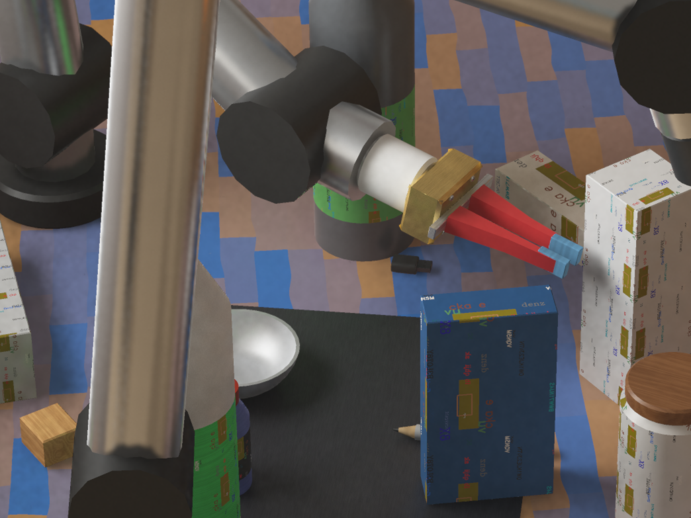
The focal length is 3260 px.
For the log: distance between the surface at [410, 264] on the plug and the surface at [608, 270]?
0.8 ft
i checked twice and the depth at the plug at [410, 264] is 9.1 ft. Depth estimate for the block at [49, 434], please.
8.4 ft
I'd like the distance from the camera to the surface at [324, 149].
8.5 ft
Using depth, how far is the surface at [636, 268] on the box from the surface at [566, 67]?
1.8 ft
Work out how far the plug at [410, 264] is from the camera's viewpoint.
9.1 ft
